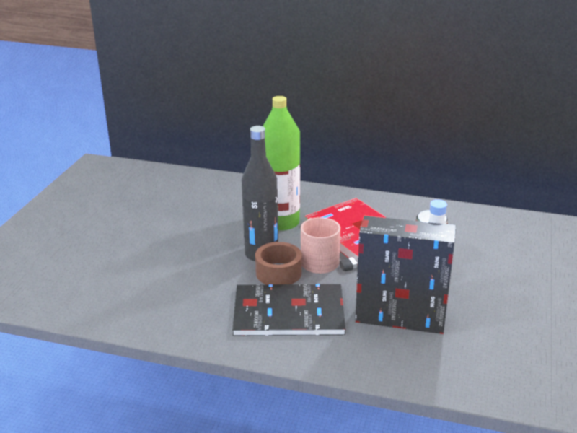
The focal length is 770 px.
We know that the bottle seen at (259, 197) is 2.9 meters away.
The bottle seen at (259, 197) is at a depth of 2.9 meters.
